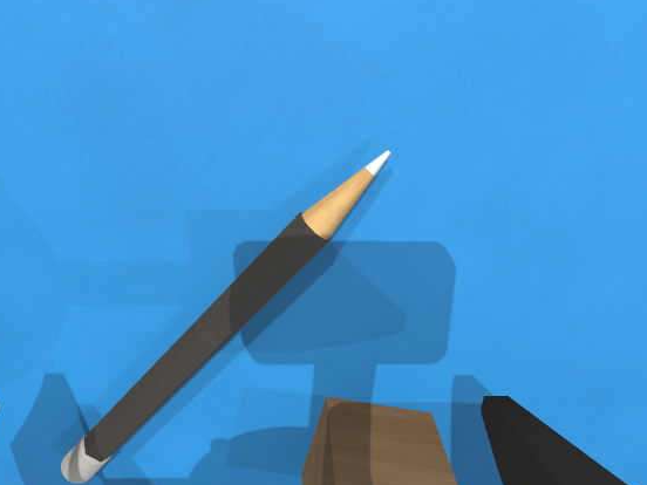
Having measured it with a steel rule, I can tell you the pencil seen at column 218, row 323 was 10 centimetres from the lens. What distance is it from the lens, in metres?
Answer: 0.1 meters
